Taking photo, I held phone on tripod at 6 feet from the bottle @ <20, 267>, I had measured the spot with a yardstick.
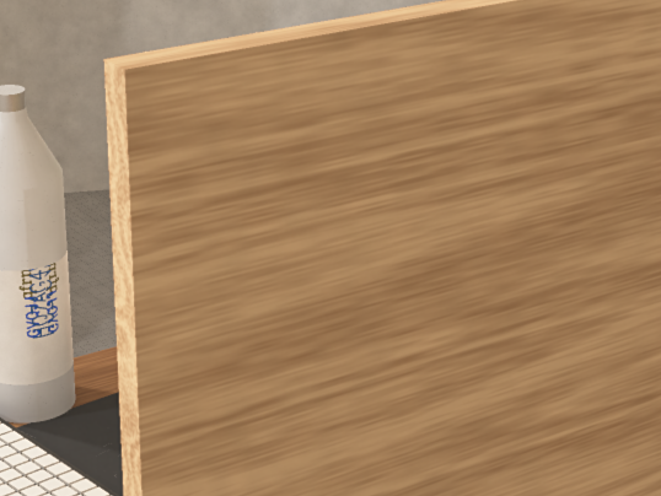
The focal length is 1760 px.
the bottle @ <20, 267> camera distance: 6 feet
